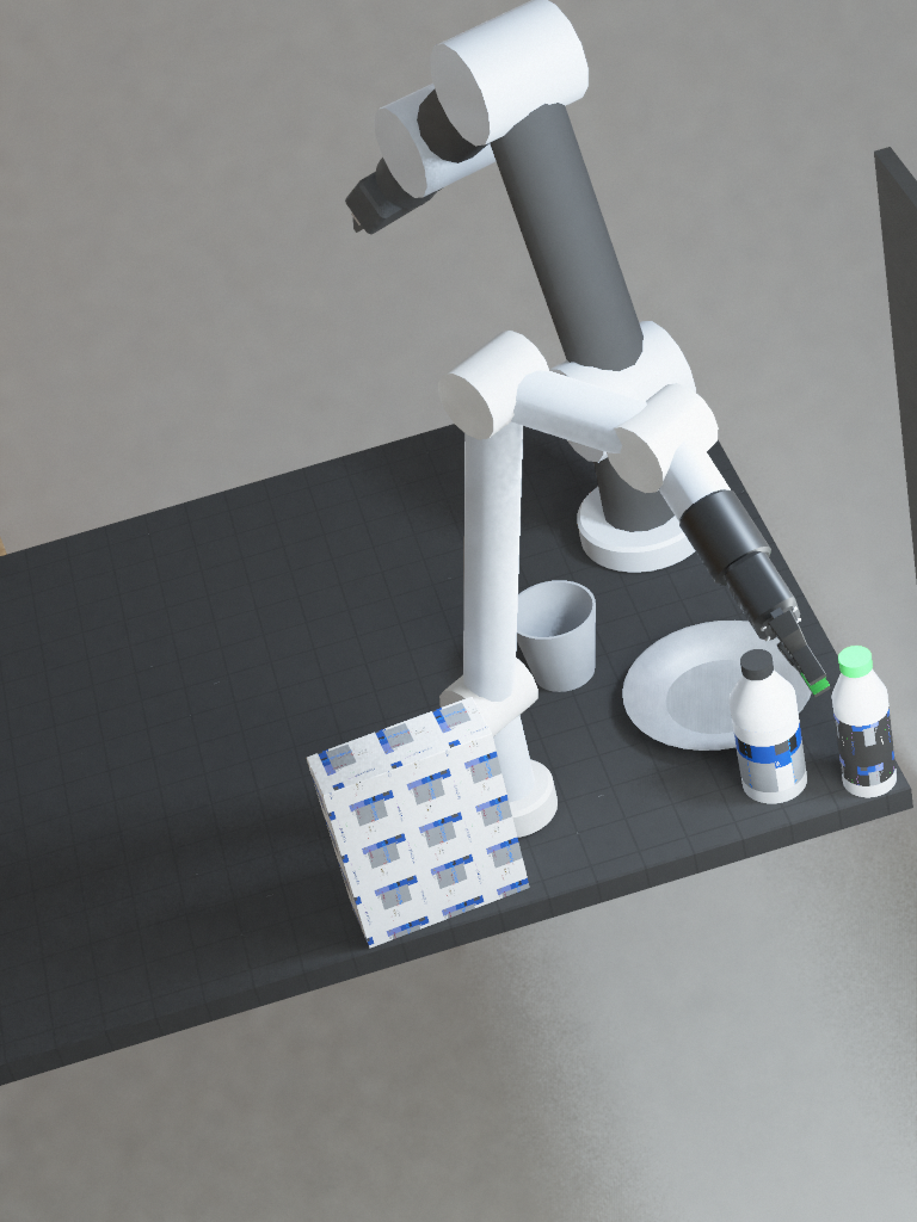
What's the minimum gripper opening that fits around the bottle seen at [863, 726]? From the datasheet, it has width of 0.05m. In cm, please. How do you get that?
Real size ≈ 5.0 cm (from the question)
There's nothing to calculate: the width is 5.0 cm.
